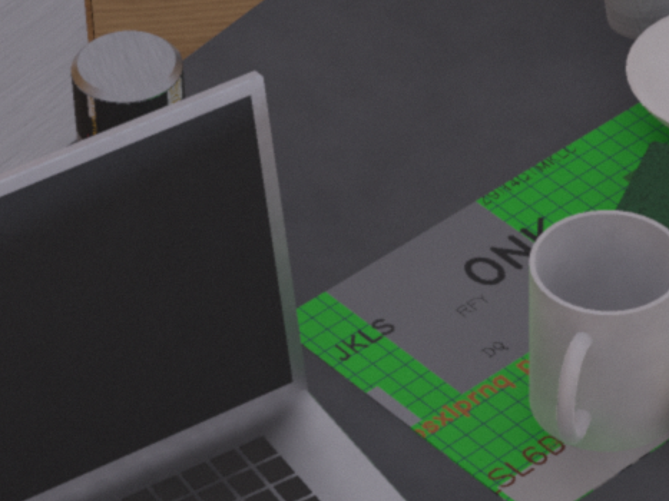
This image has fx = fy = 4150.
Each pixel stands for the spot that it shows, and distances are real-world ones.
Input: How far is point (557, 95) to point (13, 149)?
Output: about 148 centimeters
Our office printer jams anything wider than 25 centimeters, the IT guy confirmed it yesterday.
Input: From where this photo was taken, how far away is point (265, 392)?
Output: about 237 centimeters
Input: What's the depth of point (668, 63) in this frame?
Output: about 260 centimeters
